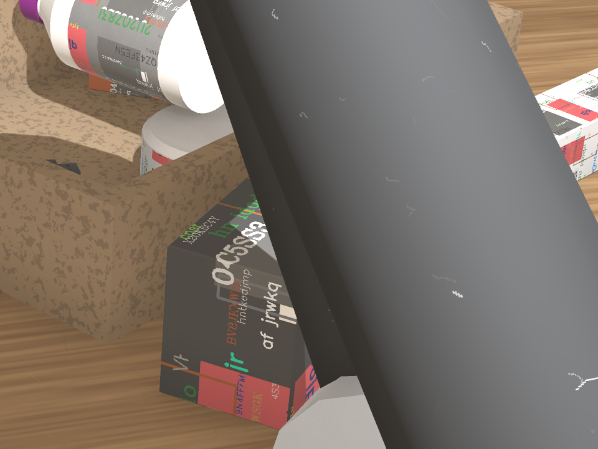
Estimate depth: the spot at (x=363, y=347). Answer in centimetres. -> around 44.3 centimetres
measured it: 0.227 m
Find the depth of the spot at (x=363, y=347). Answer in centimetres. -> 22.7 centimetres
